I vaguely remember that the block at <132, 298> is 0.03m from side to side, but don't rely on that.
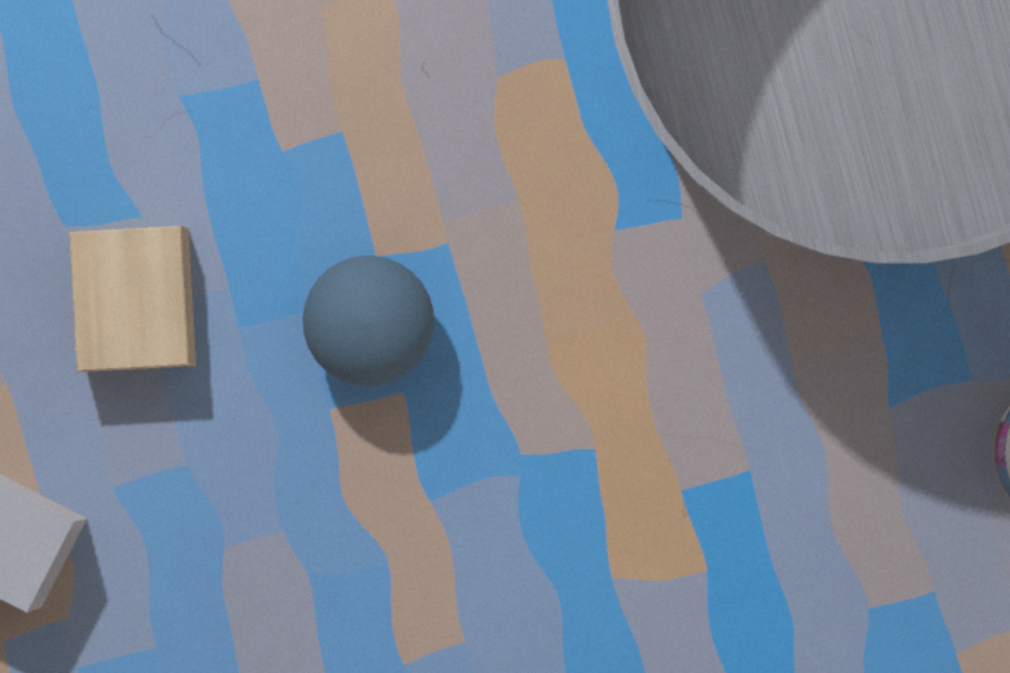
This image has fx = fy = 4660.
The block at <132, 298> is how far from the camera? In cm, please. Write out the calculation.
Actual size ≈ 3.6 cm
Edges: (73, 302), (191, 295)
Apparent size = sqrt((191 - 73)^2 + (302 - 295)^2) = 118 px
Distance from the camera = focal length * actual size / apparent size = 4660 * 3.6 / 118 = 142.2 cm
